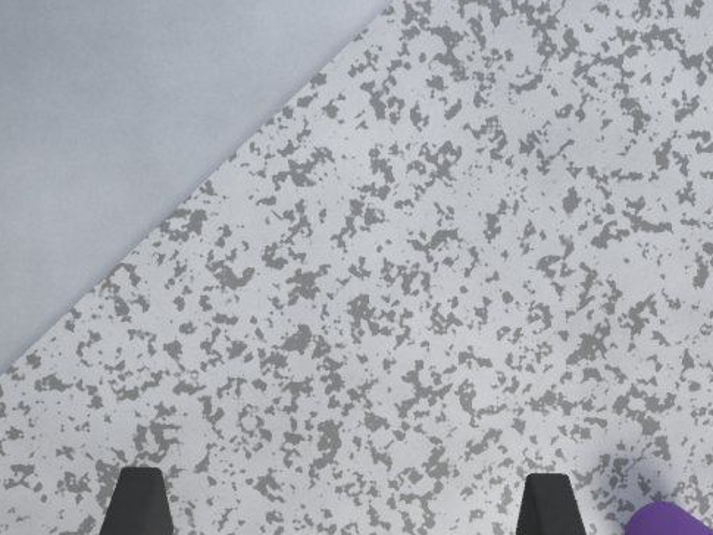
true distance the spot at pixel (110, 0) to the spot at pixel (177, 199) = 6.4 cm
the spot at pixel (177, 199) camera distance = 22.9 cm
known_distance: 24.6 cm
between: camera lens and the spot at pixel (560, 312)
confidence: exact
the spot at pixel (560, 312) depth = 24.6 cm
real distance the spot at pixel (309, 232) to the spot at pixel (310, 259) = 0.9 cm
